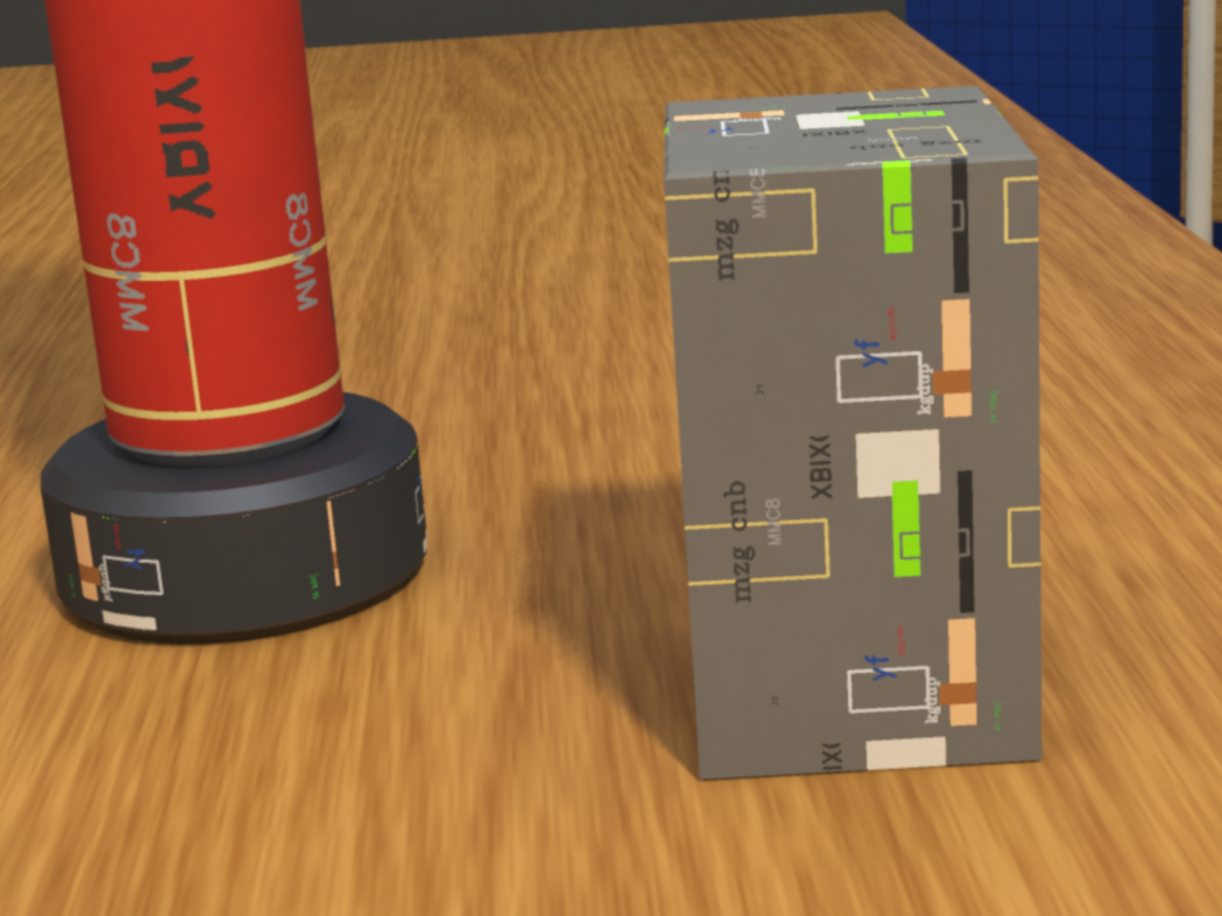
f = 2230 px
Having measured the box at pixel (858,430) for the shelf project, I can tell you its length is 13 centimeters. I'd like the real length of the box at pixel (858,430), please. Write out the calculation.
Actual size: about 13.0 cm (from the question)
No estimate is needed, so the answer is 13.0 cm.
